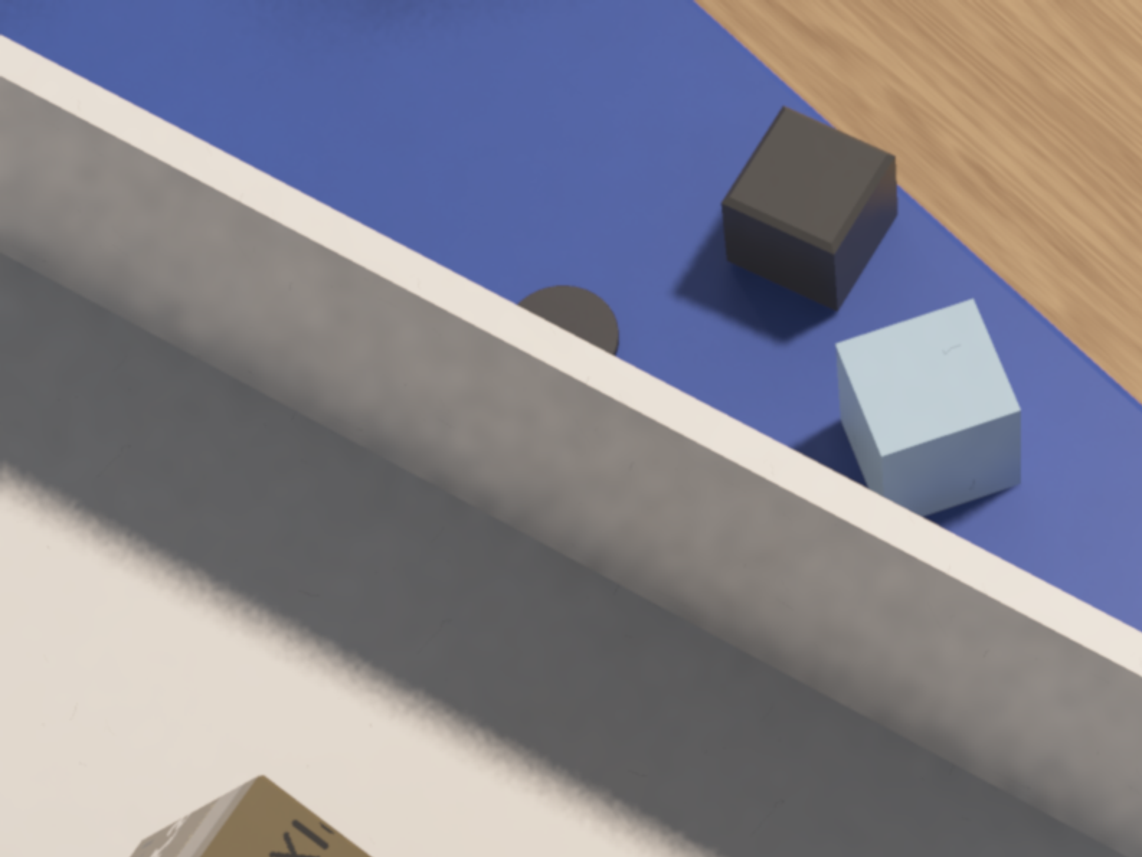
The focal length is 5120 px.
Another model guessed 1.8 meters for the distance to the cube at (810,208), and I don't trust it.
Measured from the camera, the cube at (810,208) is 0.898 meters away.
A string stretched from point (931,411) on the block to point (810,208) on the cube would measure 0.048 meters.
